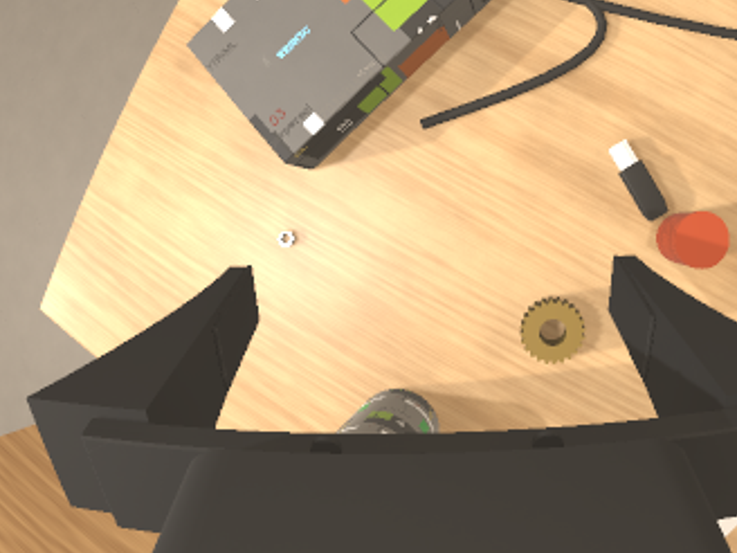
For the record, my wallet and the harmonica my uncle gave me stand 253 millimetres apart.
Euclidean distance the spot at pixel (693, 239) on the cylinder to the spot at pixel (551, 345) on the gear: 104 millimetres.
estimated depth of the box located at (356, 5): 354 millimetres.
